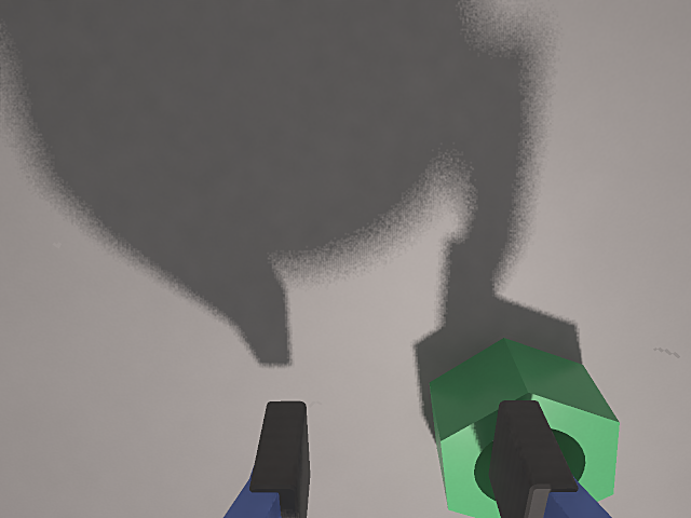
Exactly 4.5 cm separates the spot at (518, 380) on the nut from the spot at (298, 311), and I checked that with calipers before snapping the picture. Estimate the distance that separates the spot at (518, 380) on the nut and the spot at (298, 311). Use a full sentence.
Taking depth into account, the spot at (518, 380) on the nut and the spot at (298, 311) are 4.5 cm apart.
